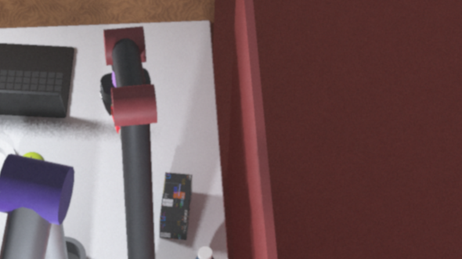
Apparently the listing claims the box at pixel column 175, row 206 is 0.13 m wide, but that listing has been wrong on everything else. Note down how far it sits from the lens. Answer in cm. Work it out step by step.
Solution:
Physical size ~ 6.2 cm
Endpoints: (161, 204), (189, 207)
Apparent size = sqrt((189 - 161)**2 + (207 - 204)**2) = 28 px
Focal length ~ 1760 px
Distance from the camera = focal length * physical size / apparent size = 1760 * 6.2 / 28 = 389.7 cm
